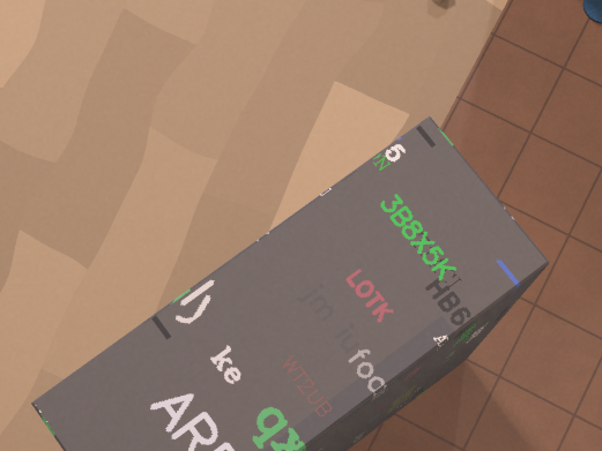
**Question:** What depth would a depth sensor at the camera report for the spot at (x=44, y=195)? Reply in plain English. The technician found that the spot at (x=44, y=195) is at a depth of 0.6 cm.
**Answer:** 0.6 cm can't be right. It looks like about 0.597 m.

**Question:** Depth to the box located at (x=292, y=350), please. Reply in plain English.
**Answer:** The depth is 0.365 m.

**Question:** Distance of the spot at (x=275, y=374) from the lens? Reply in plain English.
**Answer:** Approximately 0.364 m.

